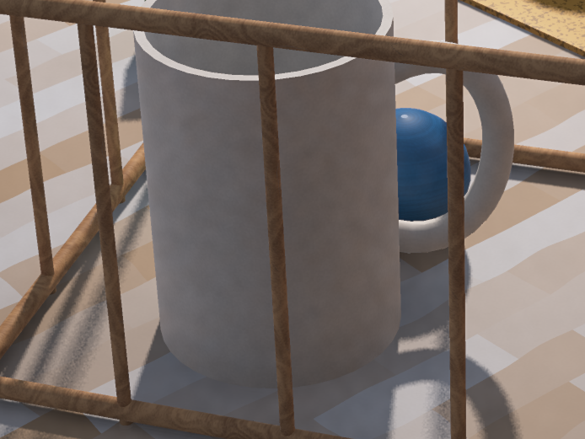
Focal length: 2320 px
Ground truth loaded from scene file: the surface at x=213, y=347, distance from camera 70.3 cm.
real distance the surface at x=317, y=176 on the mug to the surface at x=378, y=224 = 3.4 cm
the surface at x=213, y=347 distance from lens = 70.3 cm
